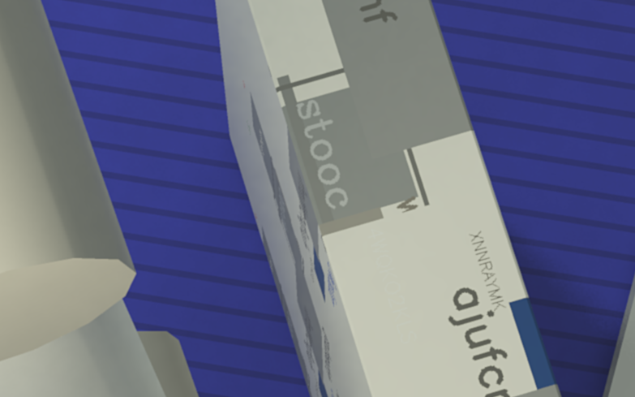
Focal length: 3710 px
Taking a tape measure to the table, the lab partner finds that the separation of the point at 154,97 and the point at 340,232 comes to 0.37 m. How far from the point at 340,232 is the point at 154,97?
0.37 m

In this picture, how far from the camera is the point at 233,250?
~1.56 m

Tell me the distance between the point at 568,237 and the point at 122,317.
~0.502 m

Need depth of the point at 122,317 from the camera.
~1.086 m

